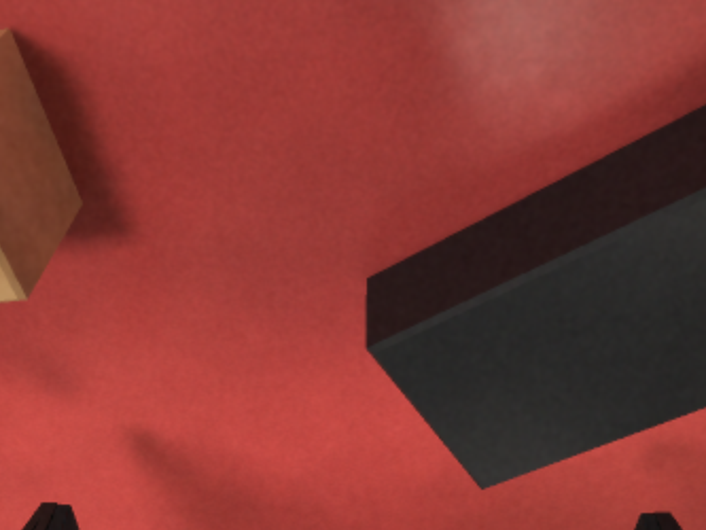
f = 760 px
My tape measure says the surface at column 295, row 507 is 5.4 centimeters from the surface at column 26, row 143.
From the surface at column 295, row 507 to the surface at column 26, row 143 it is 5.4 centimeters.
